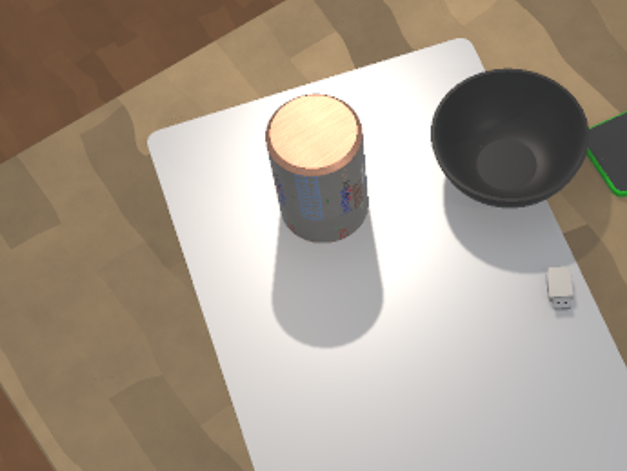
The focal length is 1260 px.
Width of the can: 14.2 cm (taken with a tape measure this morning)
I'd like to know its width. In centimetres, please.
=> 14.2 cm
